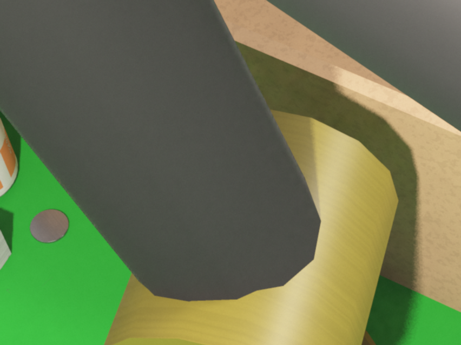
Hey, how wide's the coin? 24 mm.
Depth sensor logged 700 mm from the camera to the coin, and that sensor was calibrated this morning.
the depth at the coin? 700 mm.
